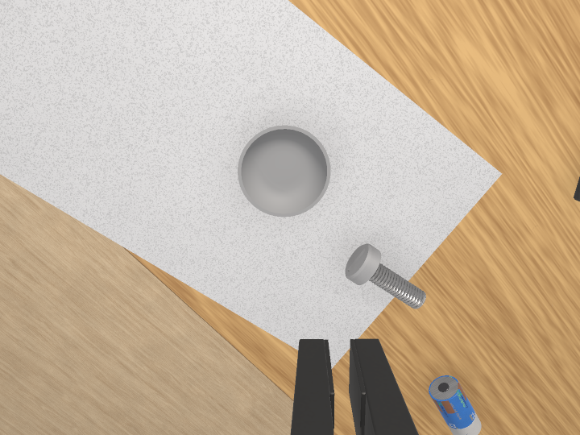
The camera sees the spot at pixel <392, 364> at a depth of 44.7 centimeters.
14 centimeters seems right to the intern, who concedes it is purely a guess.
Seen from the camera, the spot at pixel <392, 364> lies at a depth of 44.7 centimeters.
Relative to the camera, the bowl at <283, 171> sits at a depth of 37.2 centimeters.
